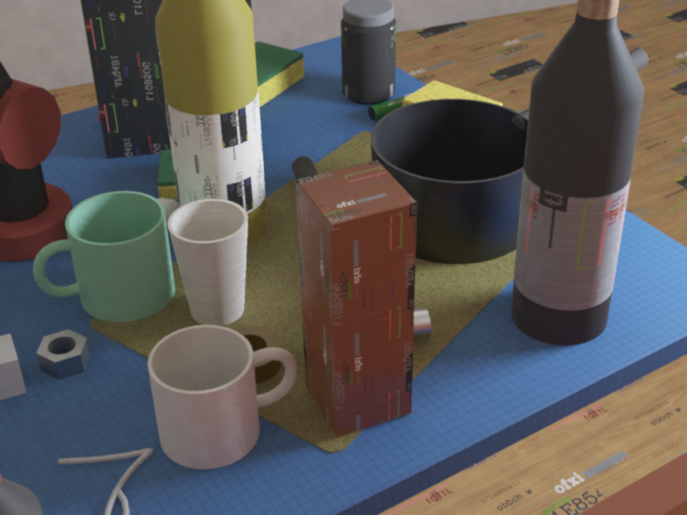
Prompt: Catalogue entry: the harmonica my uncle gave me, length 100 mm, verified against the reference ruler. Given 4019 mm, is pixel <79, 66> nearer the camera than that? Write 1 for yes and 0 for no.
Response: 1

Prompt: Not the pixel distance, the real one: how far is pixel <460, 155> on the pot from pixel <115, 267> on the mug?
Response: 410 mm

